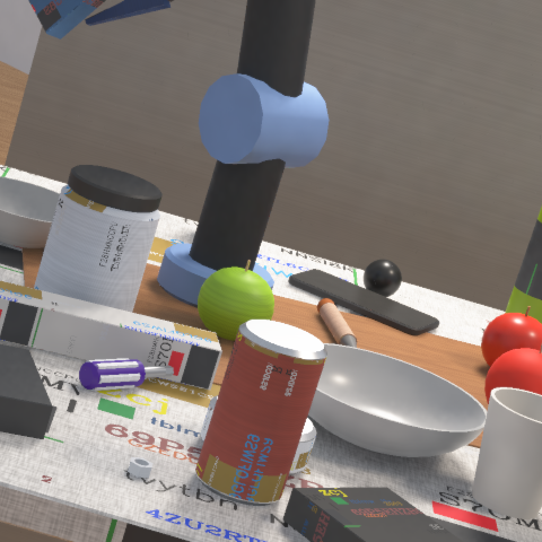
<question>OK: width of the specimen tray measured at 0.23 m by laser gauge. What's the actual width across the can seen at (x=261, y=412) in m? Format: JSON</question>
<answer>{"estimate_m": 0.06}</answer>
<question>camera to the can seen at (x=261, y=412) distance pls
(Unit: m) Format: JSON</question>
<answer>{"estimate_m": 1.49}</answer>
